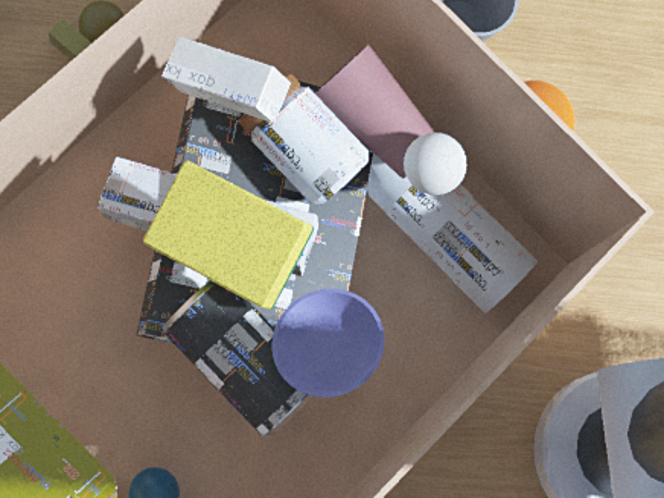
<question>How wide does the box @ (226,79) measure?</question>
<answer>About 0.04 meters</answer>
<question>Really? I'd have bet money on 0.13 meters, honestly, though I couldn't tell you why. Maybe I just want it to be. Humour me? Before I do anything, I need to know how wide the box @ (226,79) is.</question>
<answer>About 0.04 meters</answer>
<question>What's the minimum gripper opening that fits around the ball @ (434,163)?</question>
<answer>About 0.05 meters</answer>
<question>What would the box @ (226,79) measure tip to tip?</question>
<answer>About 0.1 meters</answer>
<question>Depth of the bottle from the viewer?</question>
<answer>About 1.34 meters</answer>
